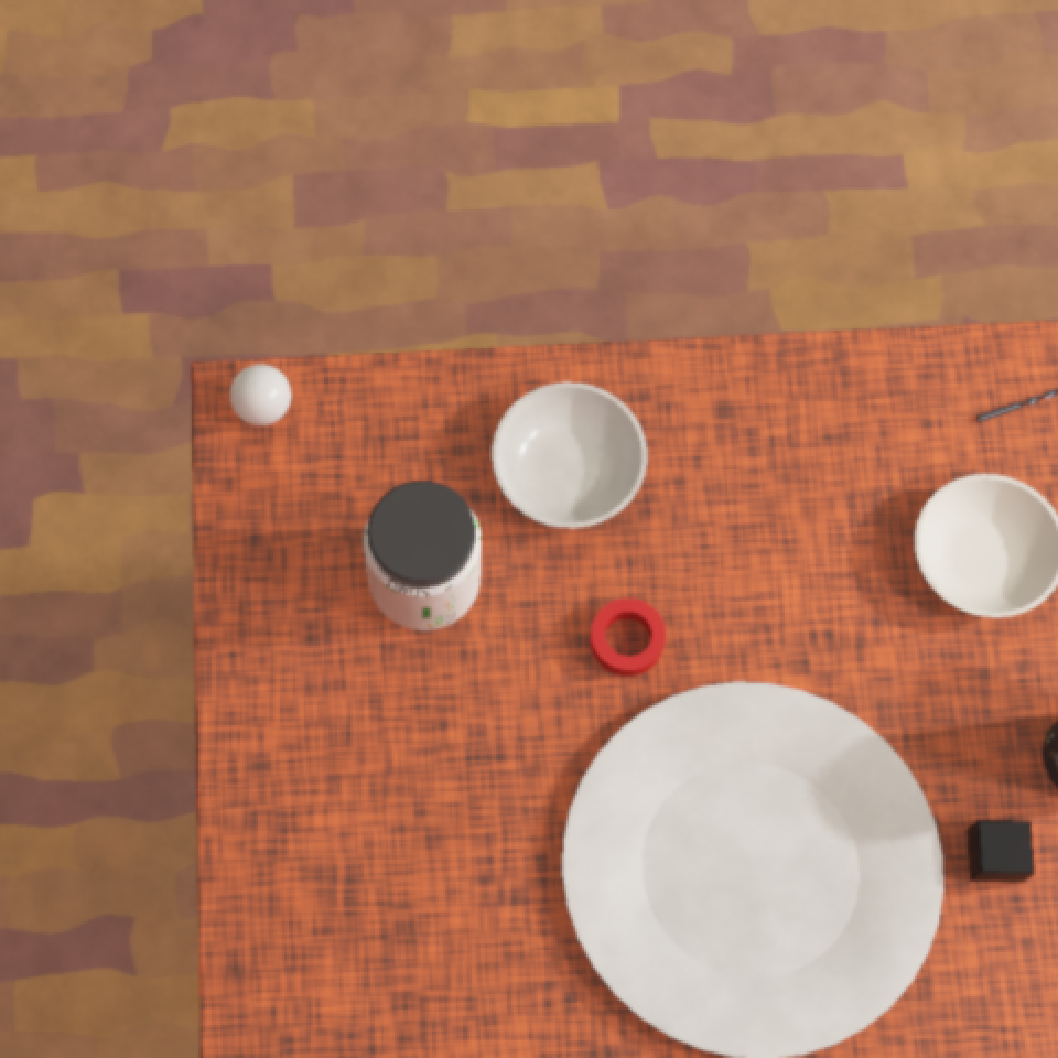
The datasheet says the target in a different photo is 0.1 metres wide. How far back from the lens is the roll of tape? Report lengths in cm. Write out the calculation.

Actual size ≈ 4.9 cm
Endpoints: (591, 637), (664, 637)
Size in the image = 664 - 591 = 73 px
Focal length ≈ 2300 px
Distance = focal length * actual size / size in the image = 2300 * 4.9 / 73 = 154.4 cm
